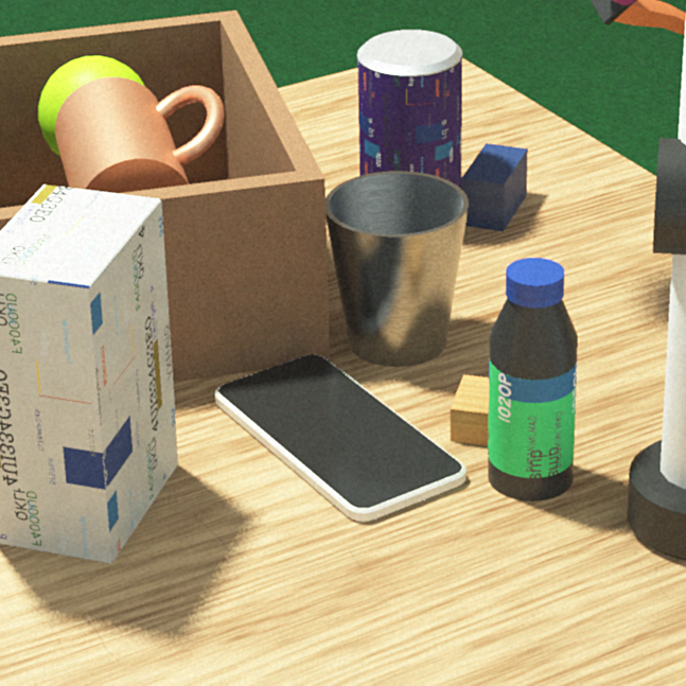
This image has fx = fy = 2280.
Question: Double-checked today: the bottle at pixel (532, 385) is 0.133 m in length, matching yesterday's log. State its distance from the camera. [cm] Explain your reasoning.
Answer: Physical size ≈ 13.3 cm (given)
Endpoints: (531, 501), (534, 258)
Apparent size = √((534 - 531)² + (501 - 258)²) = 243 px
Distance from the camera = focal length × physical size / apparent size = 2280 × 13.3 / 243 = 124.8 cm
